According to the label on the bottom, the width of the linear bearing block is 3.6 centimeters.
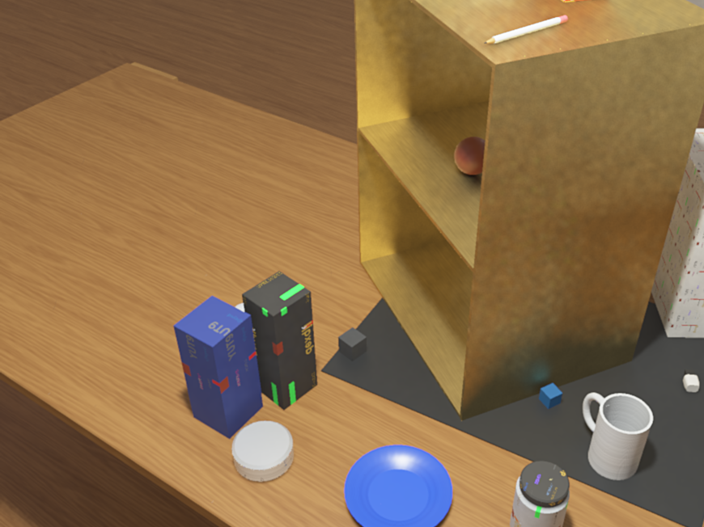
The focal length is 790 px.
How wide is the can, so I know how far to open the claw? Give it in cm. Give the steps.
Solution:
Distance from the camera ≈ 110.5 cm
Edges: (232, 451), (293, 451)
Apparent span = 293 − 232 = 61 px
Real span = distance from the camera × apparent span ÷ focal length = 110.5 × 61 ÷ 790 = 8.5 cm
